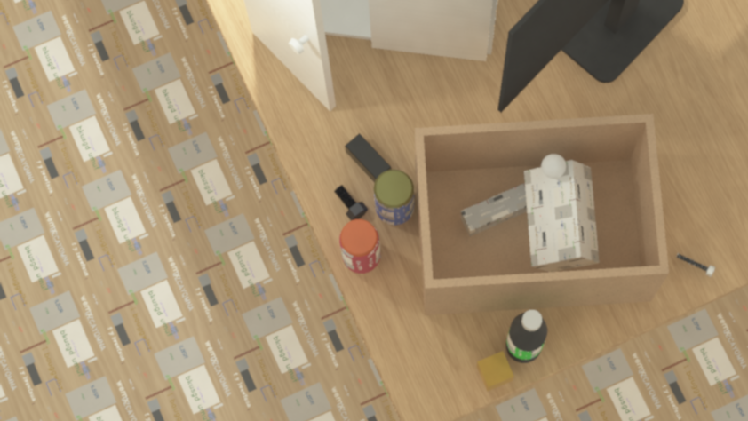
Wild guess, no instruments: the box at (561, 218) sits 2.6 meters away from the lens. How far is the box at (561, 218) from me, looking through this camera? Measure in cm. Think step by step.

True size ~ 10.8 cm
Opposite edges: (528, 219), (594, 213)
Size in pixels = sqrt((594 - 528)**2 + (219 - 213)**2) = 66 px
Focal length ~ 1770 px
Distance = focal length * true size / size in pixels = 1770 * 10.8 / 66 = 289.6 cm
